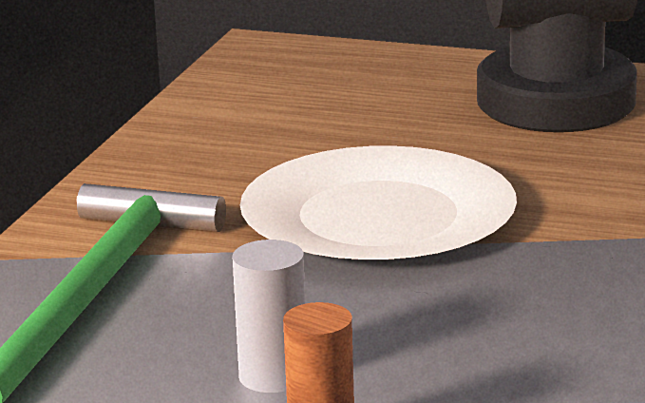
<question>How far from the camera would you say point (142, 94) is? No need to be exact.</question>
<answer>It's about 3.49 m away.</answer>
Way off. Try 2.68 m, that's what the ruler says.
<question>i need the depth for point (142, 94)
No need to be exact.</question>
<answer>The depth is 2.68 m.</answer>
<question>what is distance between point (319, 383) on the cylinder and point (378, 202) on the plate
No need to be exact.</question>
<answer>I get 0.29 m.</answer>
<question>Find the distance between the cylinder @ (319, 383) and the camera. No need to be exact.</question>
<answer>The depth is 0.87 m.</answer>
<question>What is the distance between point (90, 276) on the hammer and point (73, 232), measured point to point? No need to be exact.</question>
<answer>0.1 m</answer>
